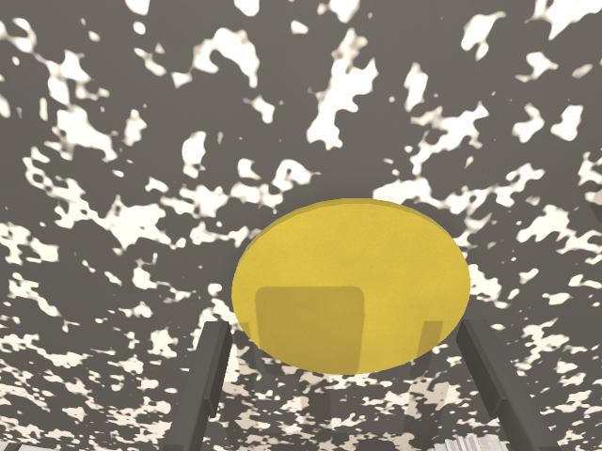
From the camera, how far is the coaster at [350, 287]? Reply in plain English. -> Roughly 13.6 centimetres.
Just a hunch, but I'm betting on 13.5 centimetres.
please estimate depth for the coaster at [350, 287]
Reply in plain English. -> It's 13.6 centimetres away.
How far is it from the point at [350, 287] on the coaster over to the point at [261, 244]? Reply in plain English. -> I'd say 4 centimetres.
